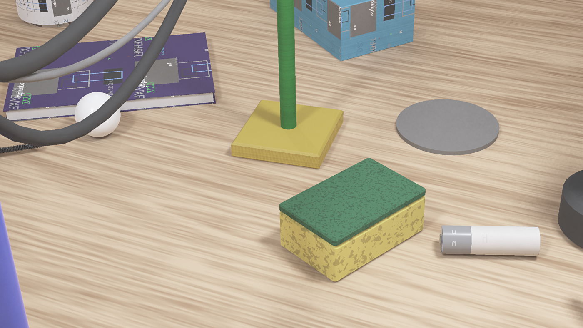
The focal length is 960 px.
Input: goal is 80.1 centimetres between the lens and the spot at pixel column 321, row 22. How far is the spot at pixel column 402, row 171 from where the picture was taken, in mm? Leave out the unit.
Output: 801
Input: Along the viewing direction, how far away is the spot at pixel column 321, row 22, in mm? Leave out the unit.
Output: 985
